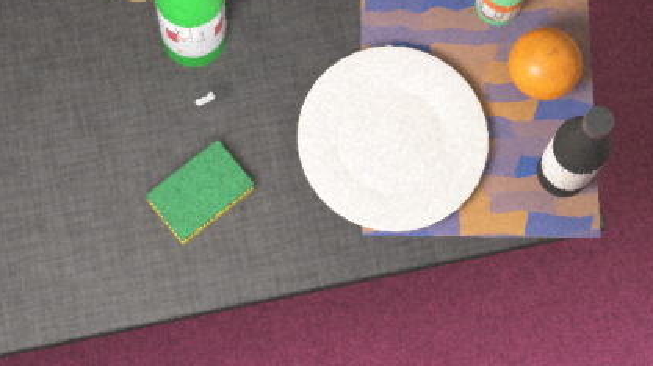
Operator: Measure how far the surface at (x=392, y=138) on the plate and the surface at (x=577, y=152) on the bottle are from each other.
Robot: 0.25 meters
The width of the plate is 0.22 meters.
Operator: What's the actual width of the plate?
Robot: 0.22 meters
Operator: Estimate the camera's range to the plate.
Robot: 2.08 meters
